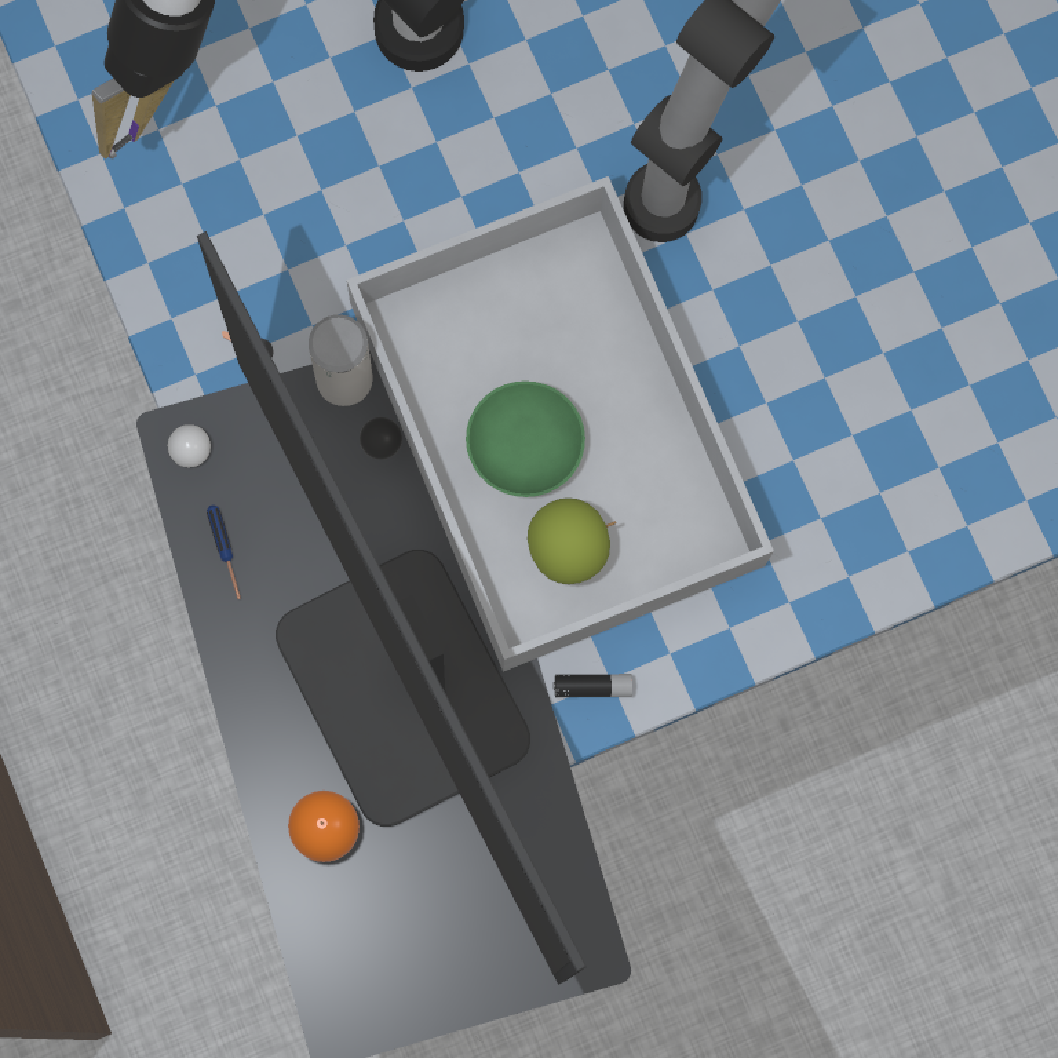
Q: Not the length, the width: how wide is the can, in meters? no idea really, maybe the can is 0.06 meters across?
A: about 0.05 meters
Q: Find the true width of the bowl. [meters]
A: about 0.11 meters
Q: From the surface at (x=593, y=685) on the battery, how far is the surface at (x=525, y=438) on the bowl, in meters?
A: about 0.24 meters
